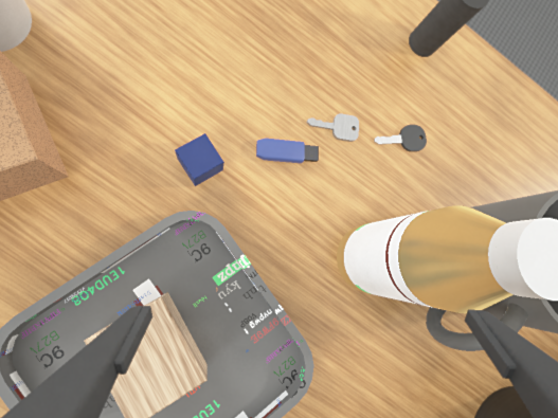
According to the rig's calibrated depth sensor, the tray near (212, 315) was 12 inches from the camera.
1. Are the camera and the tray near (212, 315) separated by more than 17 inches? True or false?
False
